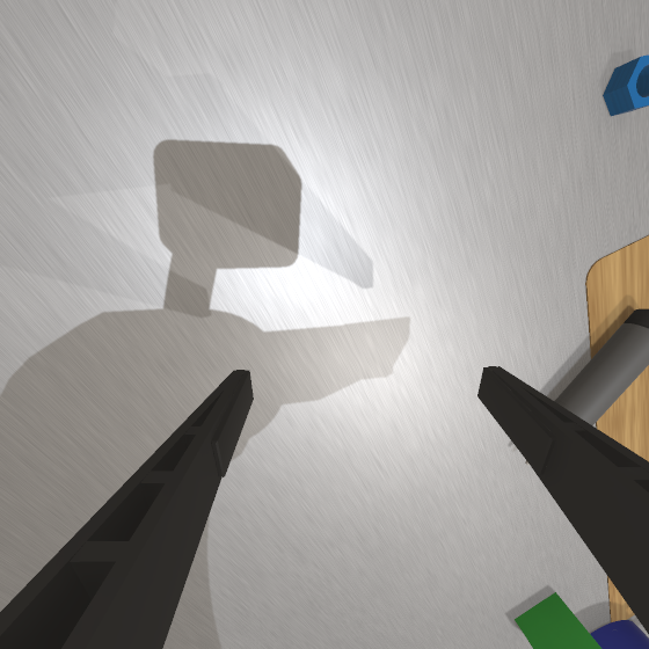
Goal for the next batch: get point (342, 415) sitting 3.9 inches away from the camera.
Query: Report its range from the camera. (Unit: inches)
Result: 5.3 inches
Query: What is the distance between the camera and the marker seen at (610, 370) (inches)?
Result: 5.6 inches
